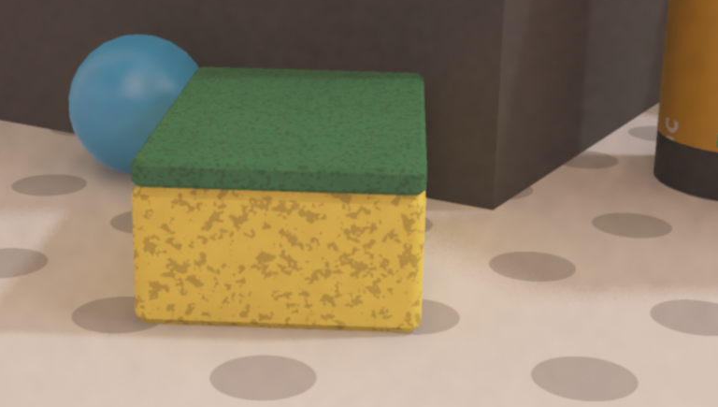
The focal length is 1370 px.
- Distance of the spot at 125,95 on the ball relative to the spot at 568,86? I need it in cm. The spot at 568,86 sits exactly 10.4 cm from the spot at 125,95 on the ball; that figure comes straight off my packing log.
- 10.4 cm
